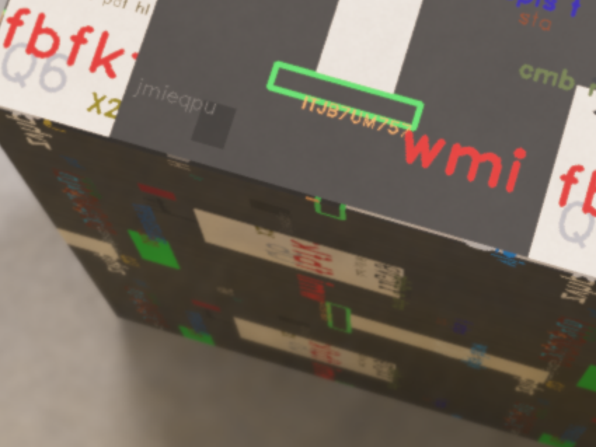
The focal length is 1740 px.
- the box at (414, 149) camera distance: 13.4 inches
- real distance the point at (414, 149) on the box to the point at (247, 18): 1.7 inches
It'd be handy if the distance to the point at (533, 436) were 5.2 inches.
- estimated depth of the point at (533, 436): 20.7 inches
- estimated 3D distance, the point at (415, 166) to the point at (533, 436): 8.1 inches
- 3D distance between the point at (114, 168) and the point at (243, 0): 1.8 inches
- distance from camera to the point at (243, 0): 13.7 inches
